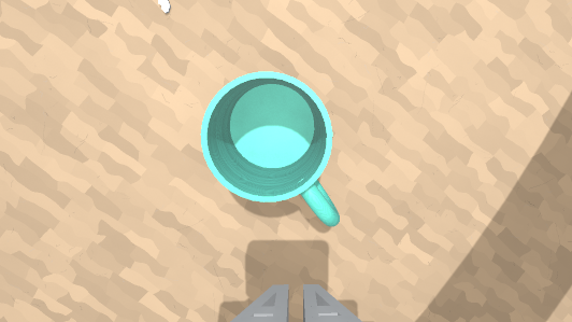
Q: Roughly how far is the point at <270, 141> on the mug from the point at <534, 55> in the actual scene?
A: 20.1 cm
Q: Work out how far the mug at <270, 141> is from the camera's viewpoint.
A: 24.8 cm
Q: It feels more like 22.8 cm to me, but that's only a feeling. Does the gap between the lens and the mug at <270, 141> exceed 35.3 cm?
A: no
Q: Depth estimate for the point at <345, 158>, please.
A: 25.4 cm
